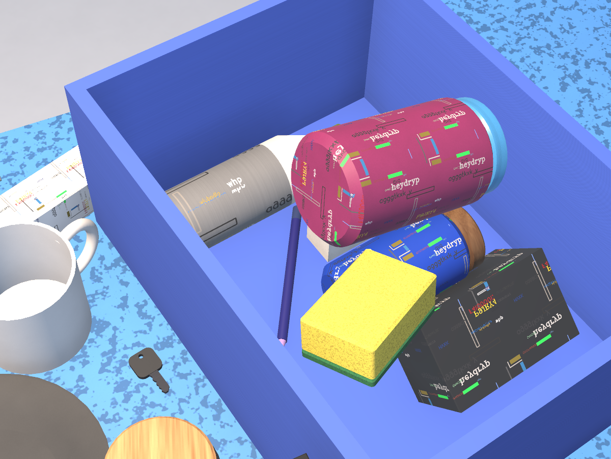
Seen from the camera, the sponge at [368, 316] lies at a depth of 26 in.
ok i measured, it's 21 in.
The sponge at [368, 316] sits 21 in from the camera.
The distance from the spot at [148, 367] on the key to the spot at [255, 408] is 4 in.
